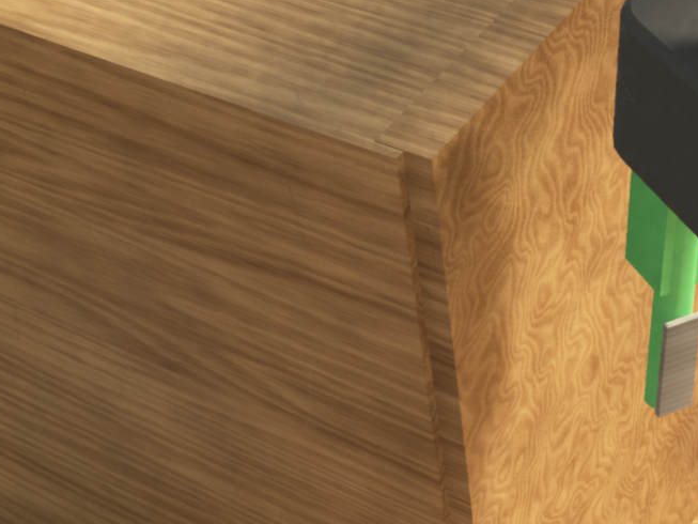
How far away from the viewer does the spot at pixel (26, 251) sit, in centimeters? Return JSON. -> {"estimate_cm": 56.2}
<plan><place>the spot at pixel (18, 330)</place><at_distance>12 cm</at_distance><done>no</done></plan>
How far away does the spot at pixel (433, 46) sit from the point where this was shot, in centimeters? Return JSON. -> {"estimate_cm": 44.2}
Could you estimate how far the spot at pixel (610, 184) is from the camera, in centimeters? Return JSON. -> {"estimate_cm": 51.5}
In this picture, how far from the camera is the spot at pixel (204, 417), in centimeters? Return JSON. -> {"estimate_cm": 56.3}
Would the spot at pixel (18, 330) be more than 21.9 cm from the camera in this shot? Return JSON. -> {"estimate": true}
